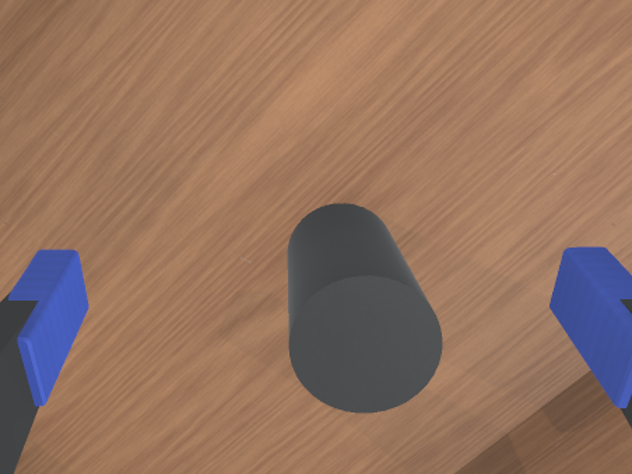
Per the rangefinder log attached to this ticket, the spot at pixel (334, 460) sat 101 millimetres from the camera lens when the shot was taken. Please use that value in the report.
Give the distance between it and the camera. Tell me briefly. From what you told me, 101 millimetres.
